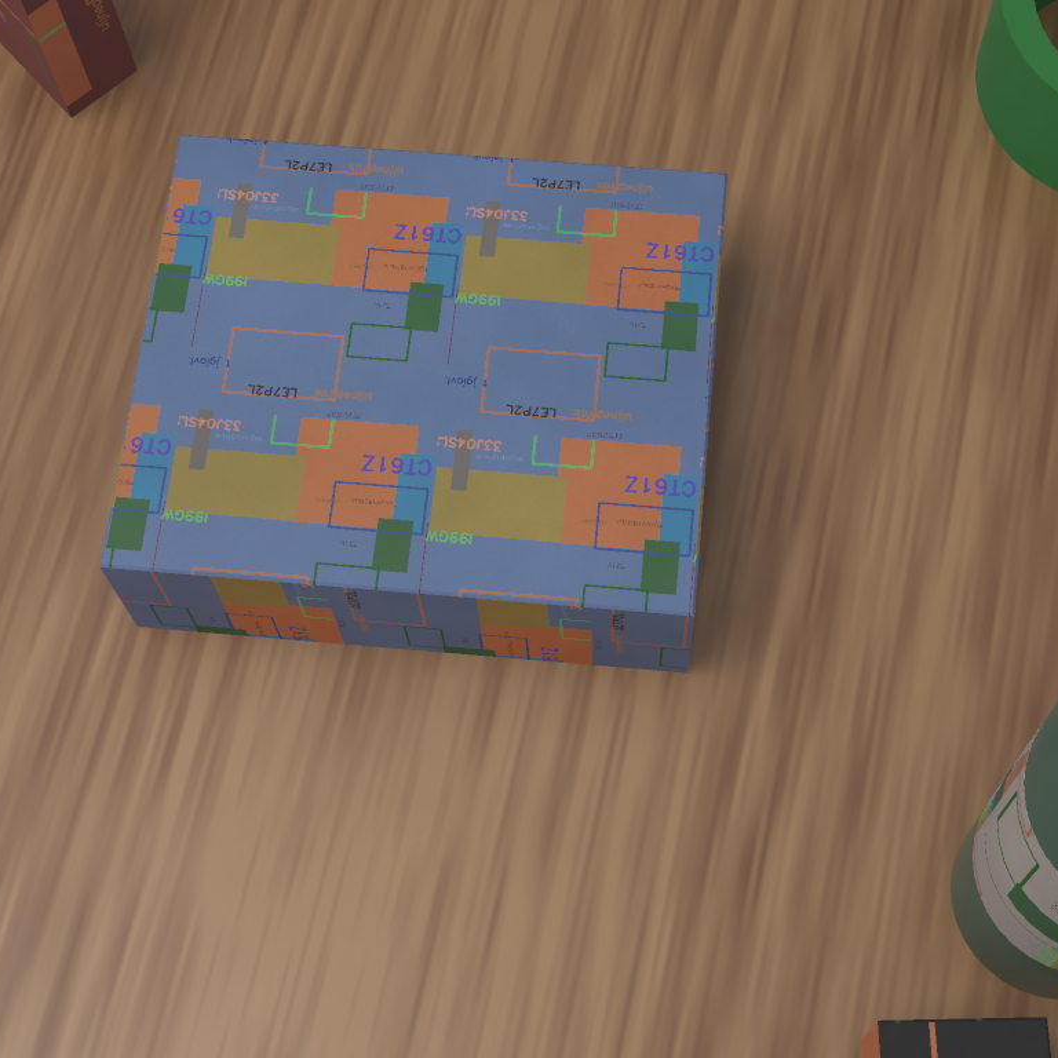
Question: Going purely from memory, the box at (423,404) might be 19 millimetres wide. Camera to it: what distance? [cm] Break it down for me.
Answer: Actual size ≈ 16.7 cm
Edge pixels: (135, 375), (708, 423)
Apparent size = √((708 - 135)² + (423 - 375)²) = 575 px
Focal length ≈ 2110 px
Depth = focal length · actual size / apparent size = 2110 · 16.7 / 575 = 61.3 cm
